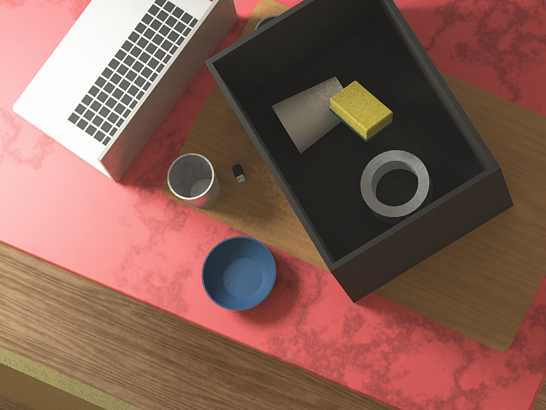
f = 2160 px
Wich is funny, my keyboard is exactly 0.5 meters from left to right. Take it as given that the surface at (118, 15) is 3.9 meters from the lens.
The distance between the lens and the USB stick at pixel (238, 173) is 3.8 meters.
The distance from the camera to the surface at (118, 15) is 3.9 meters.
